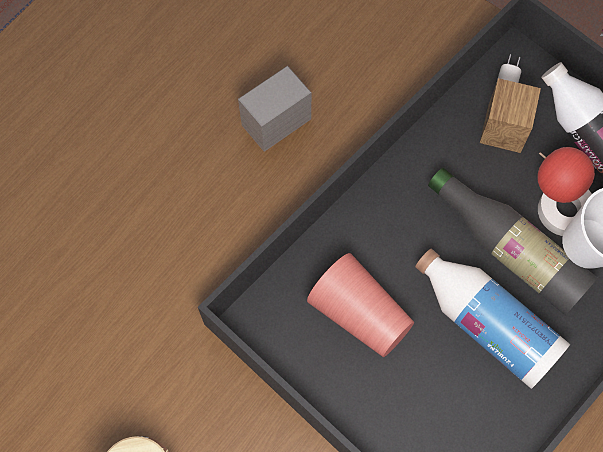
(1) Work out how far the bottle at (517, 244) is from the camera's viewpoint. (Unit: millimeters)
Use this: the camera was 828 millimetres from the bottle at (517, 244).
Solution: 828 millimetres.
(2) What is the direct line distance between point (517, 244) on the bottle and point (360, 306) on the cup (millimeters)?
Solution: 151 millimetres.
